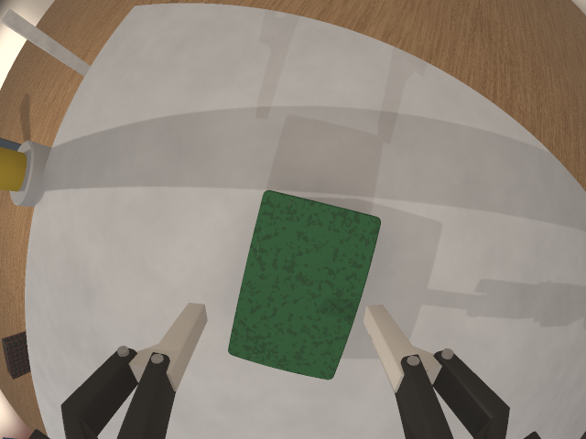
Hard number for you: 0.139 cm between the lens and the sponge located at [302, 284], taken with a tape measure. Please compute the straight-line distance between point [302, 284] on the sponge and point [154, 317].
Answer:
0.139 m
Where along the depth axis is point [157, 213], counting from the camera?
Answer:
0.182 m
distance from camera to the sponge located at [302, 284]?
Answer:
Roughly 0.139 m. The 0.139 cm figure must have the wrong number or unit.
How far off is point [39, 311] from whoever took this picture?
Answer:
0.194 m
